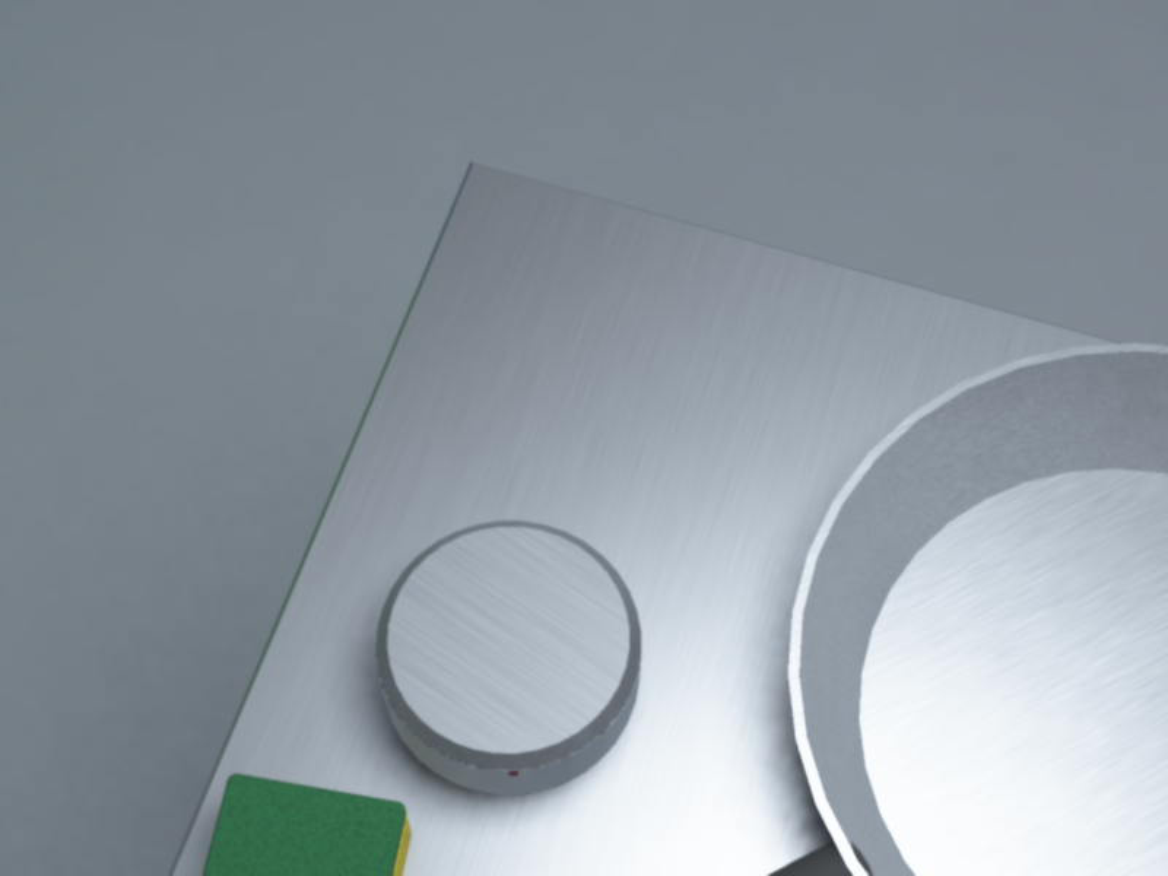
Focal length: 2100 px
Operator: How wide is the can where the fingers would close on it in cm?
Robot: The can measures 8.3cm across.
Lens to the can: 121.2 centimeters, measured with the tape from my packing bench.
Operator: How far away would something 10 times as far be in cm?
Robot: It works out to 1212cm.
